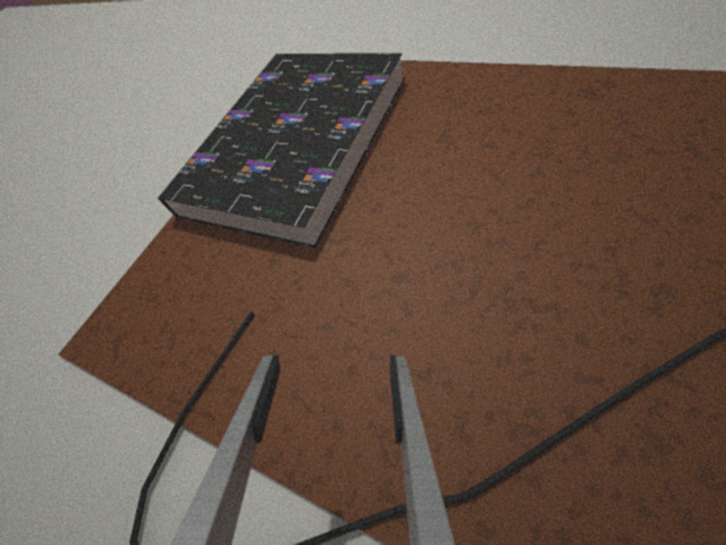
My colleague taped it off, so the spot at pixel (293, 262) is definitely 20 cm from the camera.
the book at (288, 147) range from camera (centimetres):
22
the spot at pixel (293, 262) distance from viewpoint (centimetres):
20
